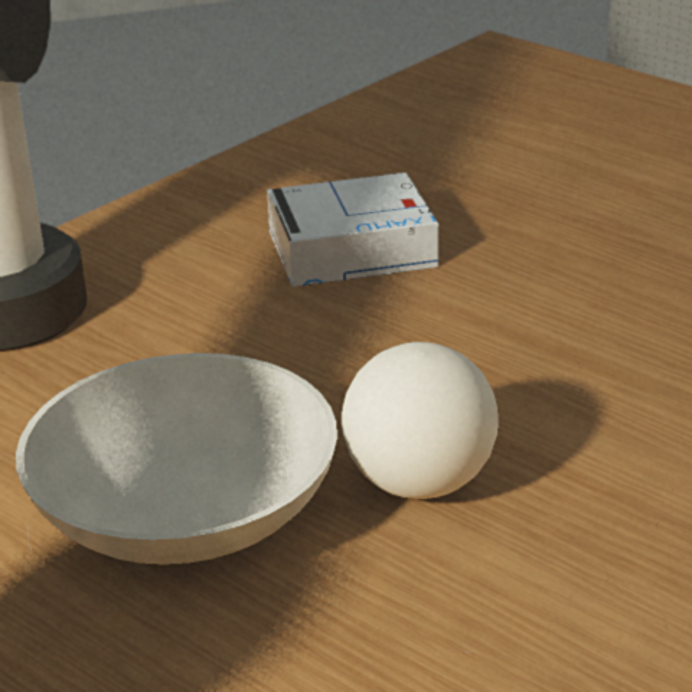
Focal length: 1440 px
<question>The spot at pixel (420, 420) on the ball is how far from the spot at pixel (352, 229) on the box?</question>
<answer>Approximately 21.6 cm</answer>
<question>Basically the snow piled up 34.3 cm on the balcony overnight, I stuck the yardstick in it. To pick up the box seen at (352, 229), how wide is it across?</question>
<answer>Approximately 9 cm</answer>
